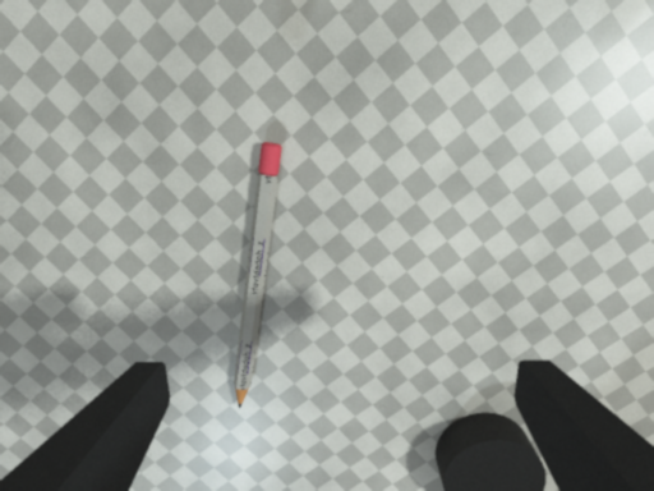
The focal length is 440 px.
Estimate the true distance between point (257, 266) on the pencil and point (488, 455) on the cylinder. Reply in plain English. Close to 14.5 cm.
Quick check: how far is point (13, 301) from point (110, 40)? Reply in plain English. It comes to 13.8 cm.
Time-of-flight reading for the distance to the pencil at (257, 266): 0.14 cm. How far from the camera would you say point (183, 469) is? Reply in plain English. It's roughly 24.9 cm from the lens.
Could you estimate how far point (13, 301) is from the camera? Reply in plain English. Its depth is about 22.3 cm.
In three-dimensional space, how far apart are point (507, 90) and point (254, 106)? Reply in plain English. Somewhere around 10.8 cm.
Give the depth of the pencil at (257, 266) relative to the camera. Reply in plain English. I think there's been a mix-up: it looks like 20.4 cm, not 0.14 cm.
